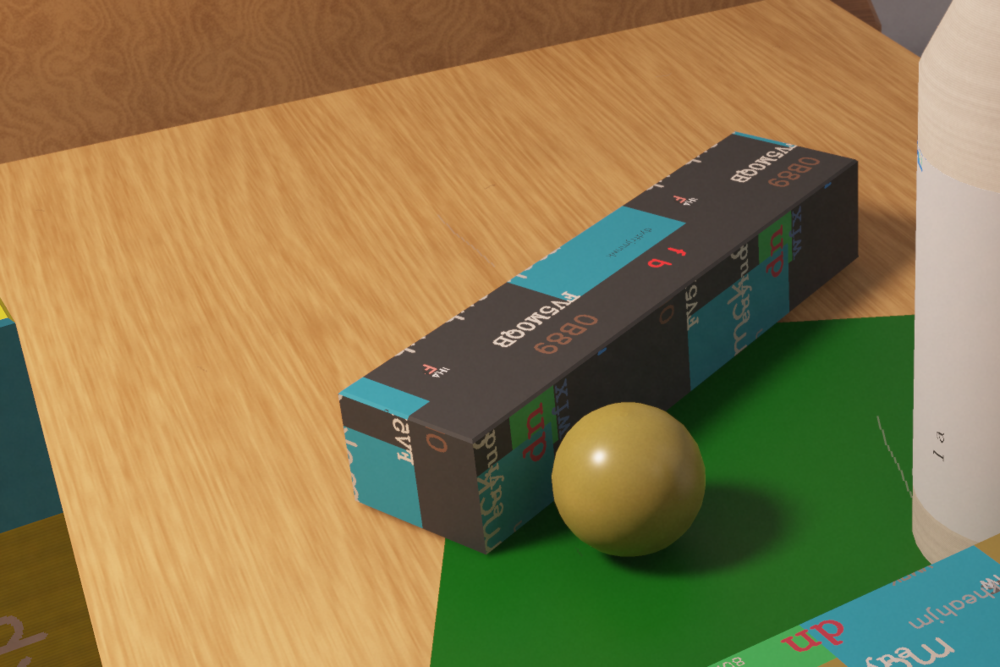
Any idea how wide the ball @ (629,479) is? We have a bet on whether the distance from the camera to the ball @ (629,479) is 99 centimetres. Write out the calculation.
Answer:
Distance from the camera ≈ 49.0 cm
Endpoints: (574, 534), (683, 425)
Size in the image = sqrt((683 - 574)^2 + (534 - 425)^2) = 154 px
Focal length ≈ 1930 px
Real size = distance from the camera * size in the image / focal length = 49.0 * 154 / 1930 = 3.9 cm
